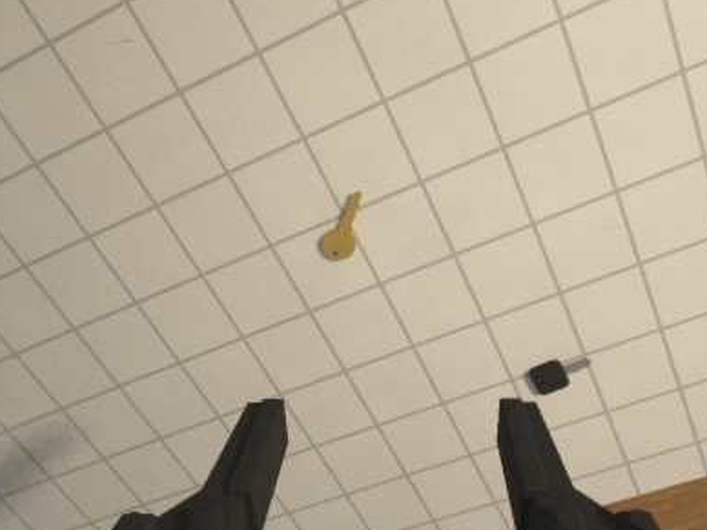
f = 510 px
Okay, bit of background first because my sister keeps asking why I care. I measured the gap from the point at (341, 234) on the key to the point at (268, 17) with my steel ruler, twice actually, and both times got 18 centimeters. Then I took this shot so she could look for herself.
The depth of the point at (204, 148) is 43 centimeters.
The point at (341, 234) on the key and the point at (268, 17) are 18 centimeters apart.
